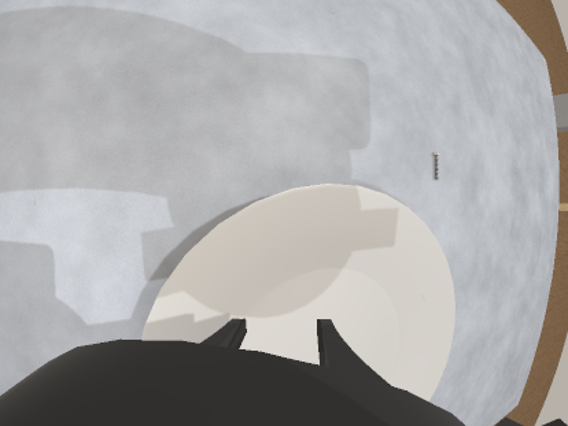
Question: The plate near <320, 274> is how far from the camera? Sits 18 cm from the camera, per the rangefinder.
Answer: 18 cm

